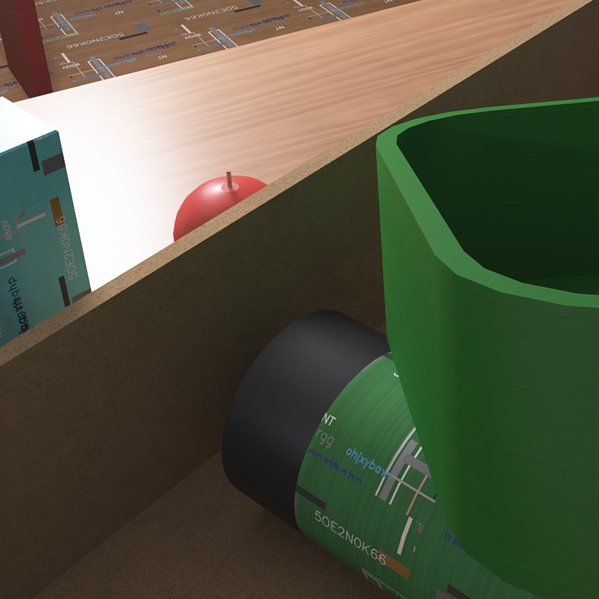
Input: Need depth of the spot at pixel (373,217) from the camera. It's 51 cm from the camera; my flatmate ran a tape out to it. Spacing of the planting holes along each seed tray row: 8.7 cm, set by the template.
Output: 51 cm.
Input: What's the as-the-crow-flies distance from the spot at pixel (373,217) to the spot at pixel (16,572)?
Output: 22.9 cm.
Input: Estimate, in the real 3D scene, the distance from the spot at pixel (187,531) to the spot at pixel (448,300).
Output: 22.9 cm.
